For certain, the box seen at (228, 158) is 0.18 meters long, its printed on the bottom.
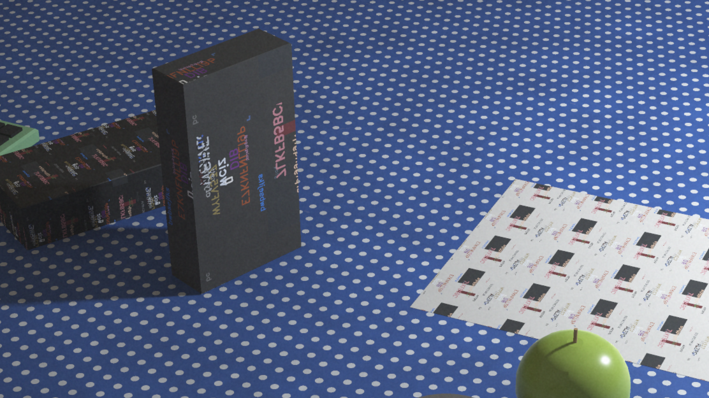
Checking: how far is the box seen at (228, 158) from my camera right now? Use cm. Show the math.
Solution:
Real span: about 18.0 cm (from the question)
Opposite edges: (220, 43), (242, 274)
Span in the image = sqrt((242 - 220)^2 + (274 - 43)^2) = 232 px
Focal length: about 1680 px
Distance = focal length * real span / span in the image = 1680 * 18.0 / 232 = 130.3 cm
